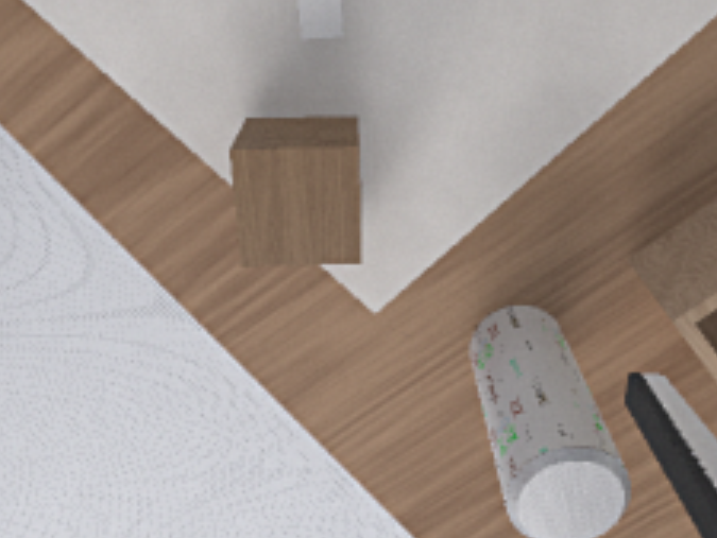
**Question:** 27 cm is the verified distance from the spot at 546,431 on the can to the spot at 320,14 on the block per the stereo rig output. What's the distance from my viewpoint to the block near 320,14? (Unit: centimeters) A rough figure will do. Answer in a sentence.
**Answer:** The z-distance from the camera to the block near 320,14 is 46 cm.

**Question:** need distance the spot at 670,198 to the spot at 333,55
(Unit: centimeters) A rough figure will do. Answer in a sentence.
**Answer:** The straight-line distance between the spot at 670,198 and the spot at 333,55 is 25 cm.

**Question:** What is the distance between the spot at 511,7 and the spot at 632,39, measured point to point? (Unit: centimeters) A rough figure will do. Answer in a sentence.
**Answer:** From the spot at 511,7 to the spot at 632,39 it is 8 cm.

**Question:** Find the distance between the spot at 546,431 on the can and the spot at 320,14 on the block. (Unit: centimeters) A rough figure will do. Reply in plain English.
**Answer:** Straight-line distance, the spot at 546,431 on the can to the spot at 320,14 on the block: 27 cm.

